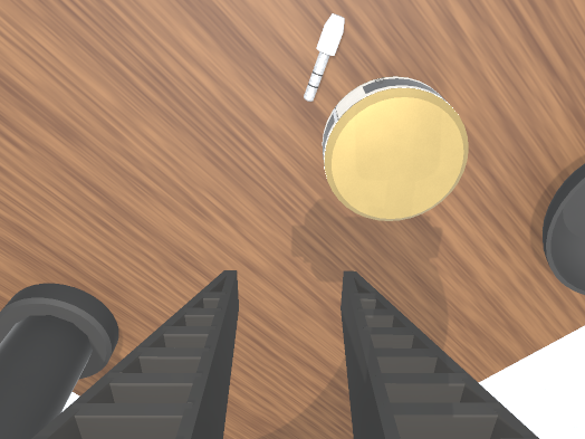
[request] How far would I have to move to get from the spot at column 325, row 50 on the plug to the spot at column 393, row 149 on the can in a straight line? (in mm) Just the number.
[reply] 68
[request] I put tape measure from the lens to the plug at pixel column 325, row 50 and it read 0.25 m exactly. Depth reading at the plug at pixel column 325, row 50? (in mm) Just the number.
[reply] 250
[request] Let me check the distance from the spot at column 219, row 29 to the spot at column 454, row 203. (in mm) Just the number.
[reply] 194
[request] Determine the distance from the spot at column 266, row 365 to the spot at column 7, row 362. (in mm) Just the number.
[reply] 194
